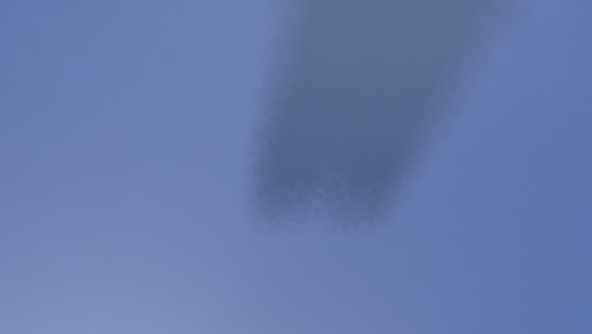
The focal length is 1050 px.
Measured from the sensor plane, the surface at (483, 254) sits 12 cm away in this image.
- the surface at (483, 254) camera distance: 12 cm
